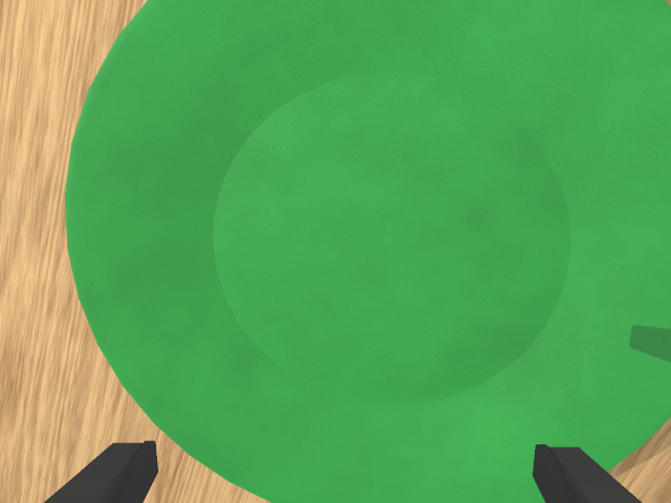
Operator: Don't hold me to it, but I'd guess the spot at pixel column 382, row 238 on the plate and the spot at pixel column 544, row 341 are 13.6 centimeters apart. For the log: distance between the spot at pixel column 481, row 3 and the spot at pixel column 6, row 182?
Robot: Around 19.4 centimeters
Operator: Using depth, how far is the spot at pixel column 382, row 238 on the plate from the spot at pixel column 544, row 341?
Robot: Around 7.6 centimeters
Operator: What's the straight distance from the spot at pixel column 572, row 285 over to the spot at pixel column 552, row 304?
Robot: Around 1.1 centimeters
